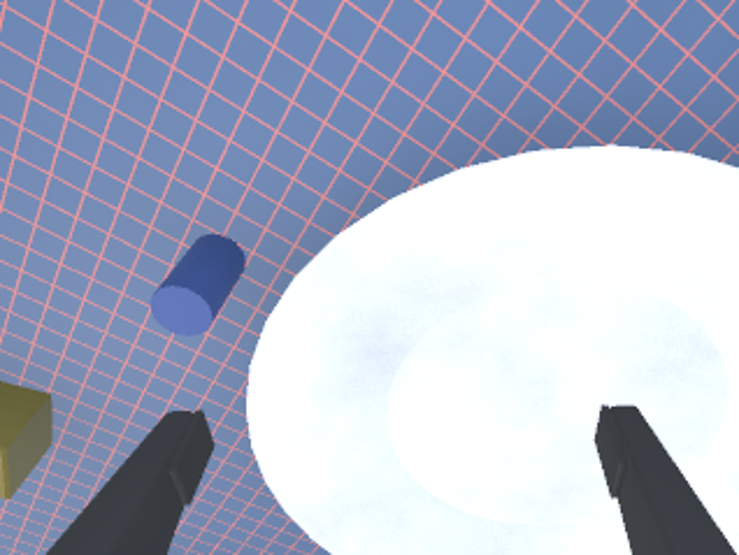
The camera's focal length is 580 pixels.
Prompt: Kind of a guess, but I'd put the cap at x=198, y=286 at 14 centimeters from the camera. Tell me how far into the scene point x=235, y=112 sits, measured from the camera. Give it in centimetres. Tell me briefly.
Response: Its depth is about 17.3 centimeters.

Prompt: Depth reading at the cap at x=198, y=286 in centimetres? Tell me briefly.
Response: Its depth is about 17 centimeters.

